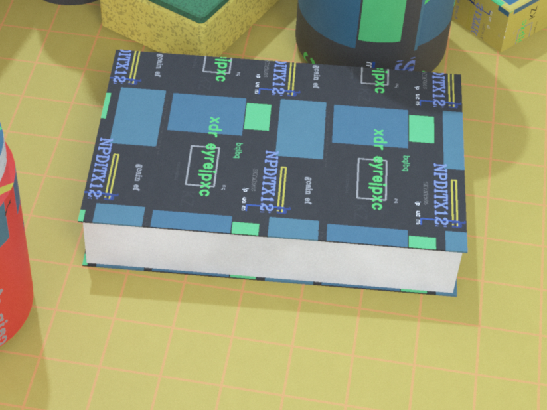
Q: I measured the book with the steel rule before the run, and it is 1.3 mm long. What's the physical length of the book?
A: About 180 mm, going by the photo. Is 1.3 mm a typo?
